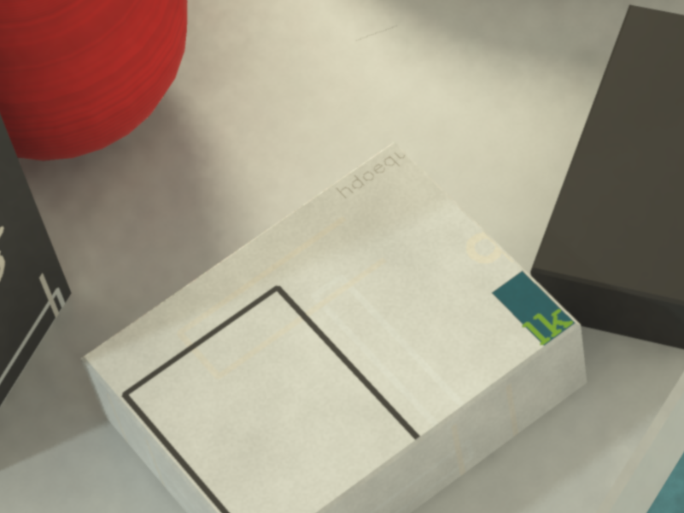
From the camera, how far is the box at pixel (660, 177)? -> 61.9 cm.
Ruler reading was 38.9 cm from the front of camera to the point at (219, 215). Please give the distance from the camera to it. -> 38.9 cm.
